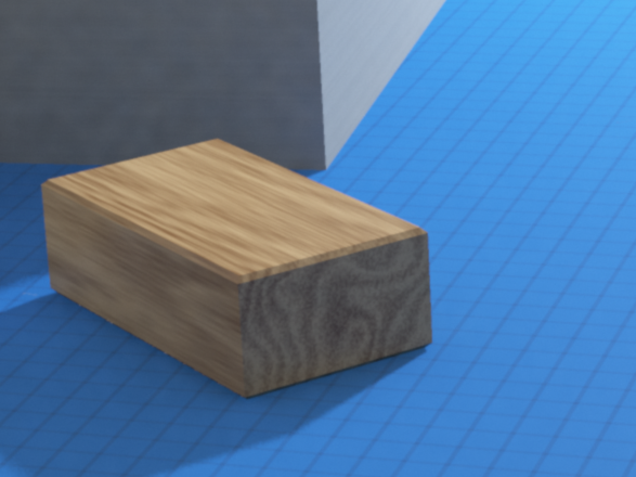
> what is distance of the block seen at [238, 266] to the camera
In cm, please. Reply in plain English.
The distance from the camera to the block seen at [238, 266] is 73.8 cm.
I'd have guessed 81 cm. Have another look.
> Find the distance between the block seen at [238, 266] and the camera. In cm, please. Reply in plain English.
The block seen at [238, 266] is at a depth of 73.8 cm.
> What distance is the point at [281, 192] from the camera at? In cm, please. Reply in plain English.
The camera sees the point at [281, 192] at a depth of 79 cm.
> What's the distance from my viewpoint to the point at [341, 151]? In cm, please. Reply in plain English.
The depth of the point at [341, 151] is 92.6 cm.
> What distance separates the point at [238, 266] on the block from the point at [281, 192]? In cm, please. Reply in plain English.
From the point at [238, 266] on the block to the point at [281, 192] it is 5.6 cm.
